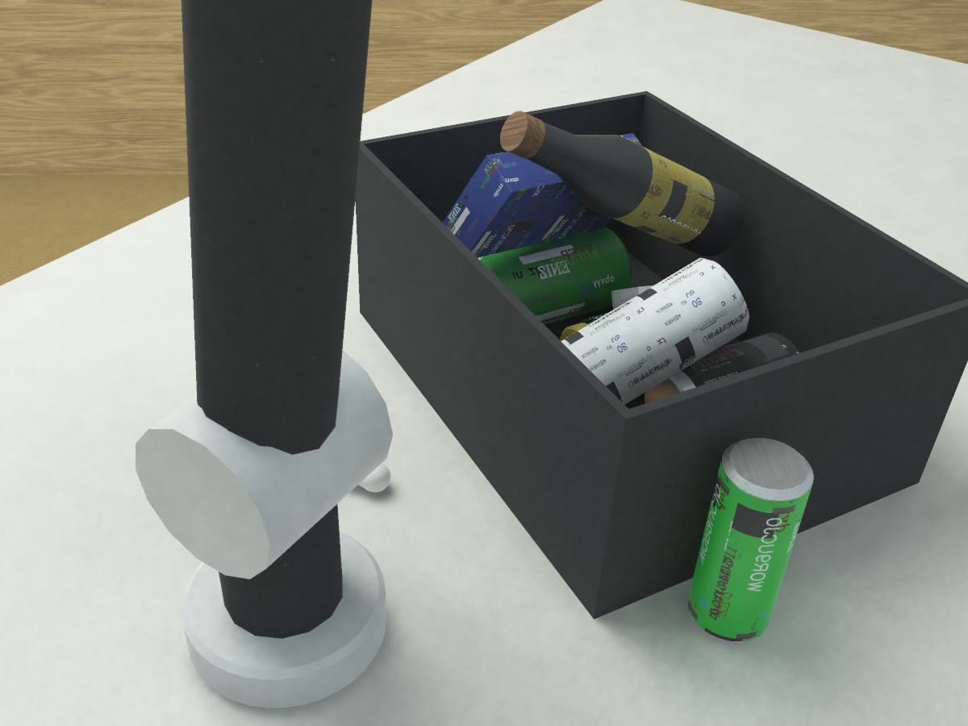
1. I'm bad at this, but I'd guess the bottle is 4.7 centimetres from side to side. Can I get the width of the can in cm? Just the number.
5.1
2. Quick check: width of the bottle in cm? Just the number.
5.8
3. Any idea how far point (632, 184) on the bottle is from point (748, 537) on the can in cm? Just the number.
29.6
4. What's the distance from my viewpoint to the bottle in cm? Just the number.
75.9
